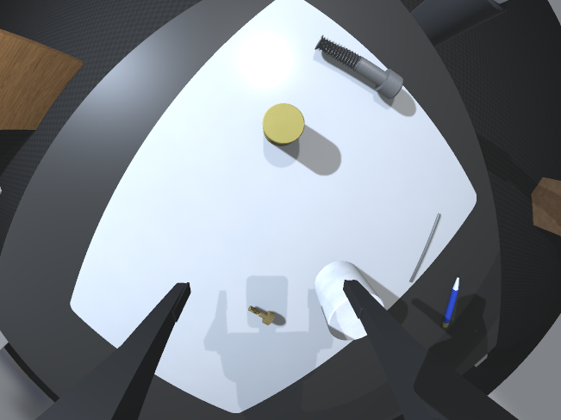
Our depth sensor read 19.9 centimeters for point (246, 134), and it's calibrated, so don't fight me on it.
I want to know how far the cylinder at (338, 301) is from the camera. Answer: The depth is 17.3 centimeters.
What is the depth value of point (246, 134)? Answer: The camera is 19.9 centimeters from point (246, 134).
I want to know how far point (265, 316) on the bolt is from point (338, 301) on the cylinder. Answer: I get 9.3 centimeters.
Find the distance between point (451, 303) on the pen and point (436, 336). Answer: It comes to 7.4 centimeters.
